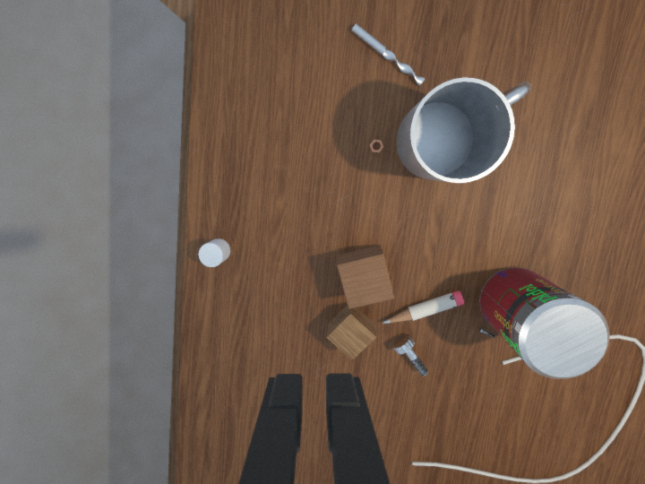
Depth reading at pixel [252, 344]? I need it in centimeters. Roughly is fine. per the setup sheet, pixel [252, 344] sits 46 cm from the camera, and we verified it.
46 cm
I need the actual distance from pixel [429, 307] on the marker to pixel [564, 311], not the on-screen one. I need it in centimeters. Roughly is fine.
13 cm
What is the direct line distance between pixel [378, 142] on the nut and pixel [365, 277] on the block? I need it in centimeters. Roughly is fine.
14 cm
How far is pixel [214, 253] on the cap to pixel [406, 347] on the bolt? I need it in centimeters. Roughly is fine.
23 cm
